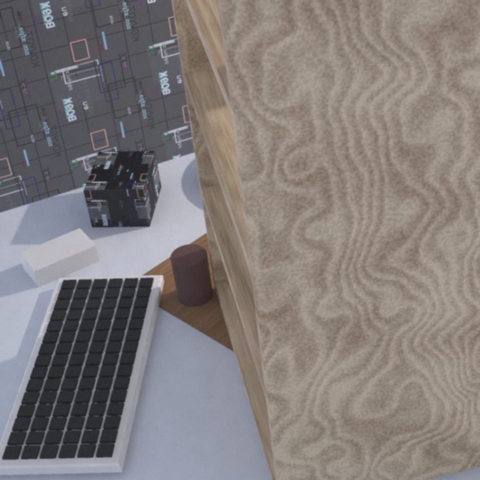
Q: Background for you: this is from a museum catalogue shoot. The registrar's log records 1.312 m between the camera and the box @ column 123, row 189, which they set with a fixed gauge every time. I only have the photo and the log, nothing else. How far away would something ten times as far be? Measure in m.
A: 13.12
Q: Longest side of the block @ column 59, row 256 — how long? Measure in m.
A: 0.088
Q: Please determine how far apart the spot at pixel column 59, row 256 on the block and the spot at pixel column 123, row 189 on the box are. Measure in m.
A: 0.123
